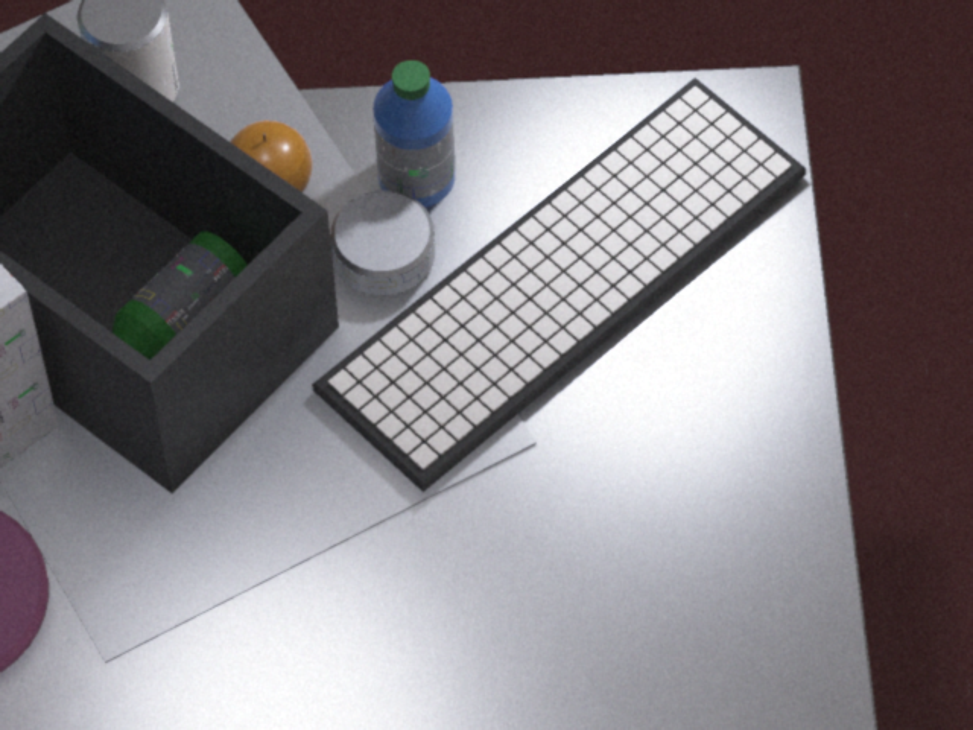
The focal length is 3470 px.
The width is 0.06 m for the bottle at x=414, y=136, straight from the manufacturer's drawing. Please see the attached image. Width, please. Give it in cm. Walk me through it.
Actual size = 6.0 cm (from the question)
No estimate is needed, so the answer is 6.0 cm.
